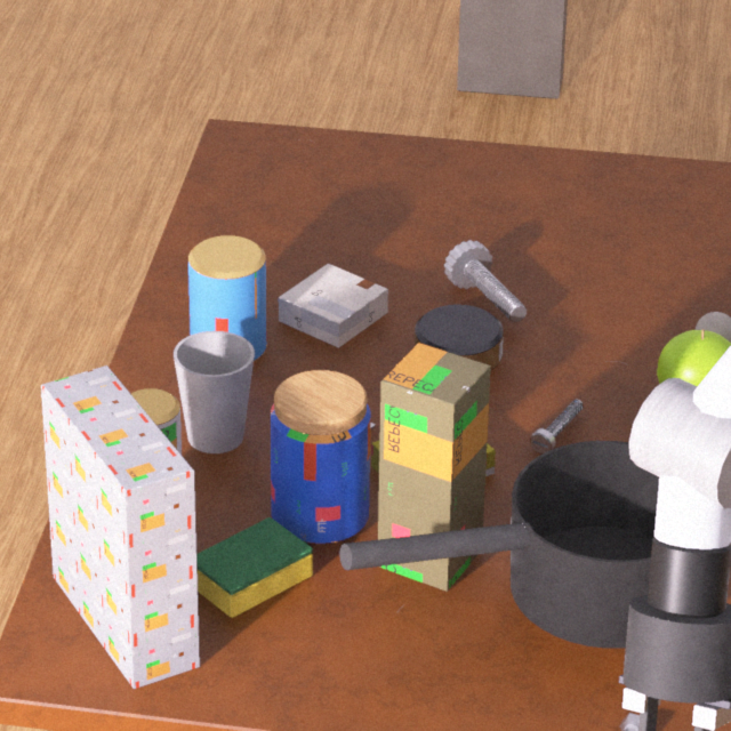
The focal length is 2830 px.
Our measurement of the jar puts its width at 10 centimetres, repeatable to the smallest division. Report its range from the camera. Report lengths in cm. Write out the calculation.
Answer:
True size = 10.0 cm (your figure)
Edges: (271, 456), (369, 456)
Apparent size = 369 - 271 = 98 px
Distance from the camera = focal length * true size / apparent size = 2830 * 10.0 / 98 = 288.8 cm
